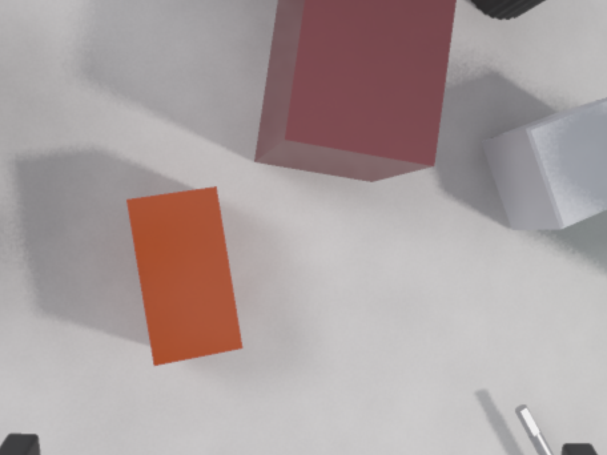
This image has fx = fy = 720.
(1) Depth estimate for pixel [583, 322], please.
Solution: Around 25.8 centimeters
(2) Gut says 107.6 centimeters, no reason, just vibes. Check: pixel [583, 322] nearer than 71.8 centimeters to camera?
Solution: Yes
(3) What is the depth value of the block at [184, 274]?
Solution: Around 19.6 centimeters
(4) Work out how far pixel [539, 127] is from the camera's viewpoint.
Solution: Around 21.9 centimeters
